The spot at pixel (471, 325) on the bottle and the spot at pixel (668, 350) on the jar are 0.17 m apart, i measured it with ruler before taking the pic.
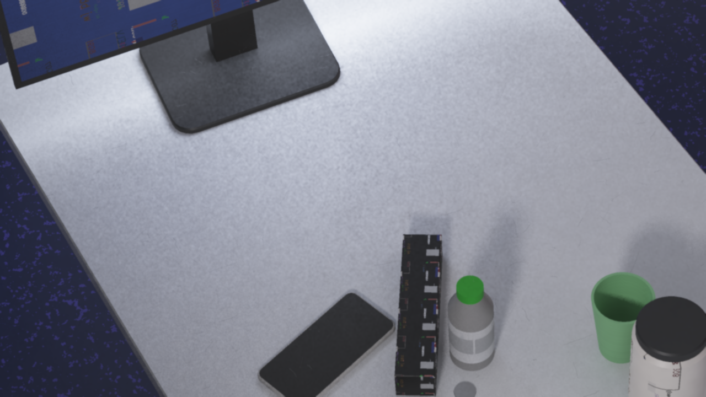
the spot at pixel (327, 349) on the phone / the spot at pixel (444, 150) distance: 0.24 m
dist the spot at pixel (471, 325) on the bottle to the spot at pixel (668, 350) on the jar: 0.17 m
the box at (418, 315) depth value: 1.98 m
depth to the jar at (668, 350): 1.86 m
